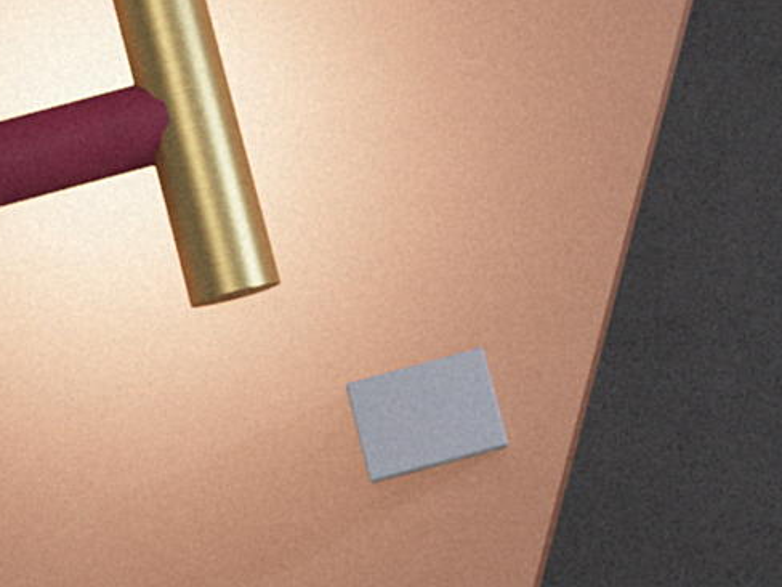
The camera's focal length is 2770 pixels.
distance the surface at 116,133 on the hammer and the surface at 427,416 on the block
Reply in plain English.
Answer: Measured in 3D, the distance from the surface at 116,133 on the hammer to the surface at 427,416 on the block is 4.8 inches.
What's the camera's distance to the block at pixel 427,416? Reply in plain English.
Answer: Measured from the camera, the block at pixel 427,416 is 30.2 inches away.
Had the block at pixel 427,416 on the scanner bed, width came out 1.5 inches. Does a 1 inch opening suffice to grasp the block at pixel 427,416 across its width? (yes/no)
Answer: no
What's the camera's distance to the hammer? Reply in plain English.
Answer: Measured from the camera, the hammer is 30.5 inches away.
